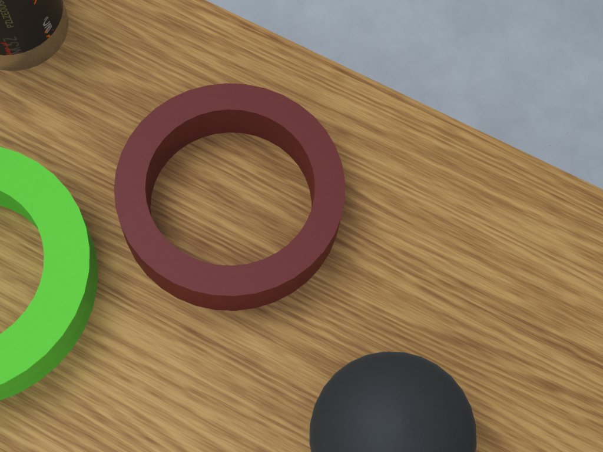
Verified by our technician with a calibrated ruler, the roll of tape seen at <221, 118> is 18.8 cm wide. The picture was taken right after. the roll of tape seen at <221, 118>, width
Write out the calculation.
Actual span ≈ 18.8 cm (given)
So the width is 18.8 cm.
